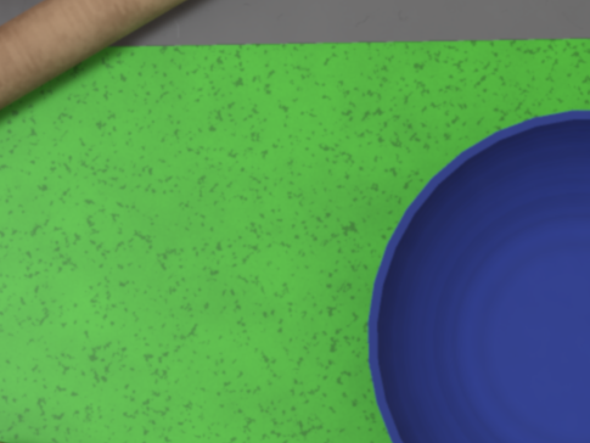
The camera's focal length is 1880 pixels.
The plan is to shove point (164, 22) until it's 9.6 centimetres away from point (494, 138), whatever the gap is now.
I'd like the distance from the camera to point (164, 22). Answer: 65.5 centimetres
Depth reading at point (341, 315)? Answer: 64.6 centimetres
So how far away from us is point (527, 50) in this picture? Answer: 65.7 centimetres
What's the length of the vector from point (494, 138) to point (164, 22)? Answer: 12.5 centimetres
